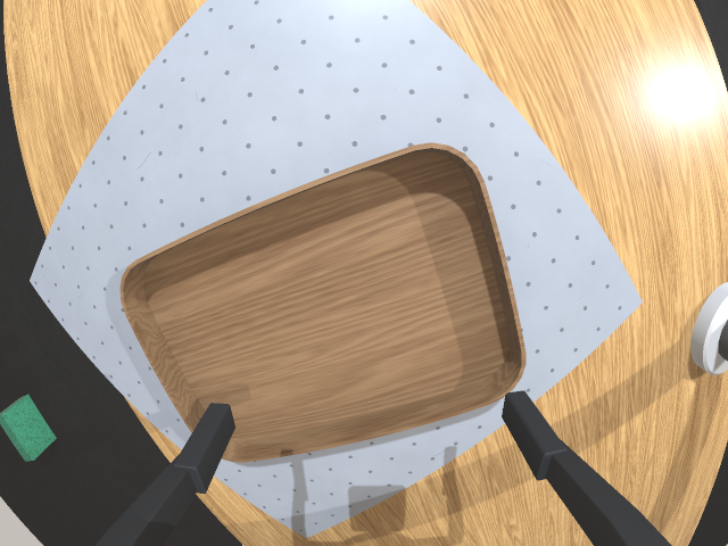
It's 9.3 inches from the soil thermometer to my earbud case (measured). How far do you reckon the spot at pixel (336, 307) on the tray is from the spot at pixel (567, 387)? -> 7.7 inches
